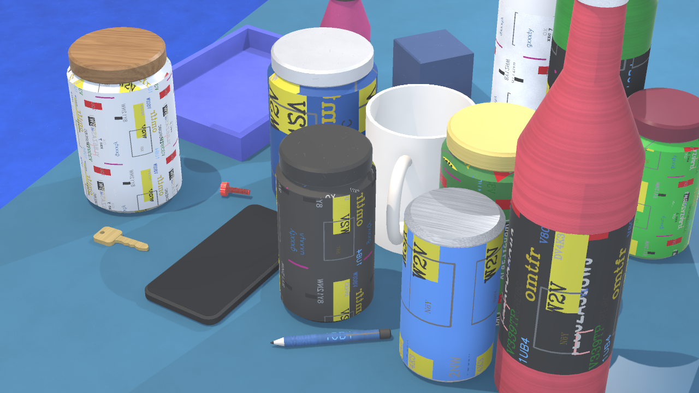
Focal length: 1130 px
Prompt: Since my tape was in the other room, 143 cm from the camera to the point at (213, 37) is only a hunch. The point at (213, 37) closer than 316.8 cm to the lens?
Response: Yes

